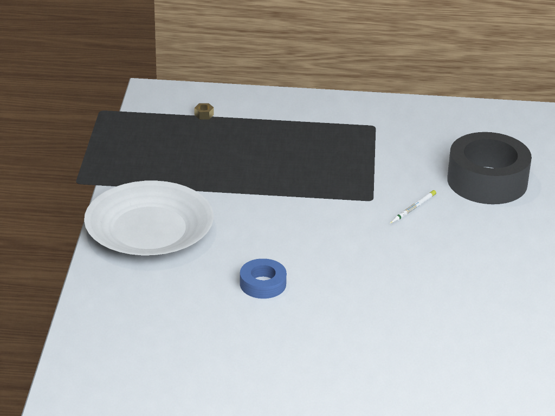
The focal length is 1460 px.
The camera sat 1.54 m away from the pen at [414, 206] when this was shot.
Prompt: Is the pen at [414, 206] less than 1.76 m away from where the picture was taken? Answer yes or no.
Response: yes

